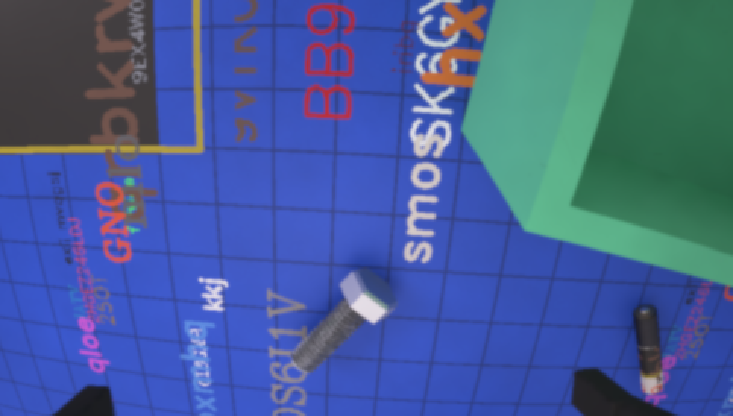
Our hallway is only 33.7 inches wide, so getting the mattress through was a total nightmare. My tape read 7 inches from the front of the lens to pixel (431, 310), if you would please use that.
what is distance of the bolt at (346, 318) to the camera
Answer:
6.5 inches.
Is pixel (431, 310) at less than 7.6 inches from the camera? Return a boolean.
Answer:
True
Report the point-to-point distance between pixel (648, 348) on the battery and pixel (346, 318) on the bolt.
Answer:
4.4 inches.
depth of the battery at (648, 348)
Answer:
6.7 inches.
